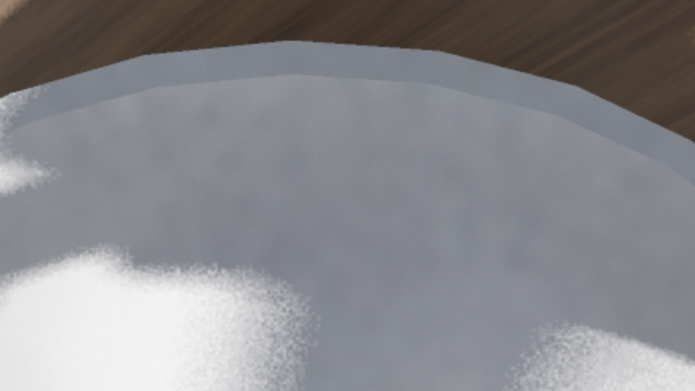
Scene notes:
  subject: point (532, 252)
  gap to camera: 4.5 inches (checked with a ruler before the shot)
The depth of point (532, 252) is 4.5 inches.
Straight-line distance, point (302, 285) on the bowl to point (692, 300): 2.5 inches.
